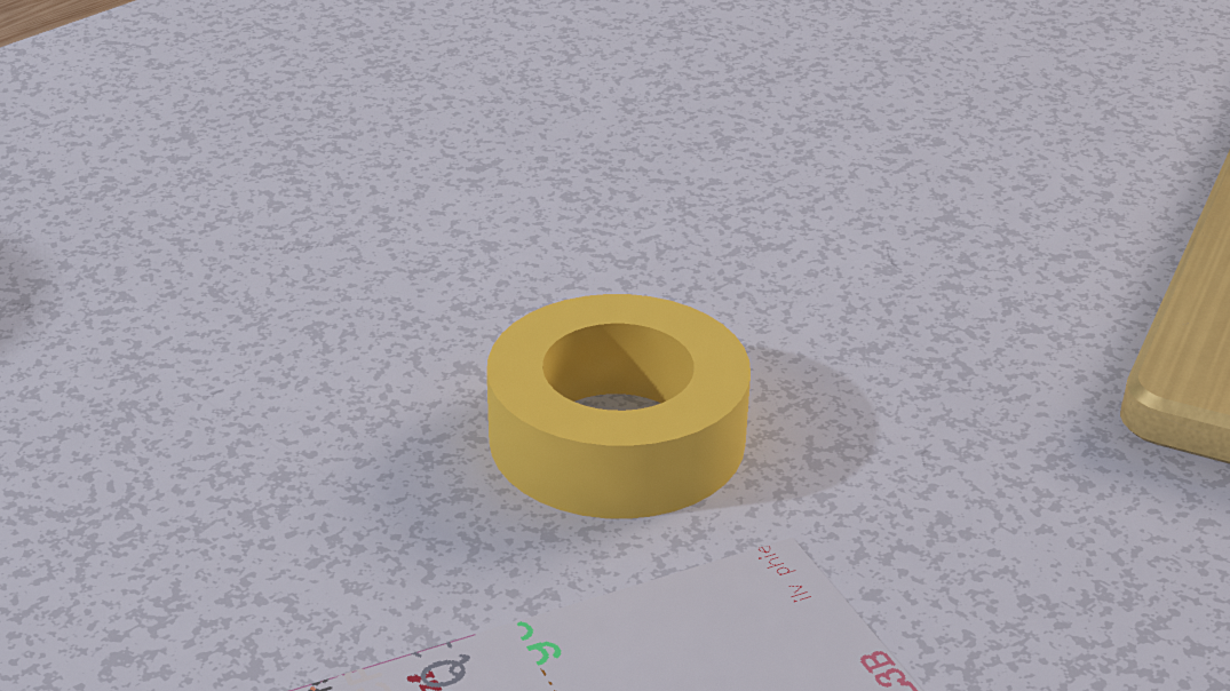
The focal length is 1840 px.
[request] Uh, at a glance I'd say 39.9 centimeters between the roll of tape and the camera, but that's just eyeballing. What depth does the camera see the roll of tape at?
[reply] Approximately 36.7 centimeters.
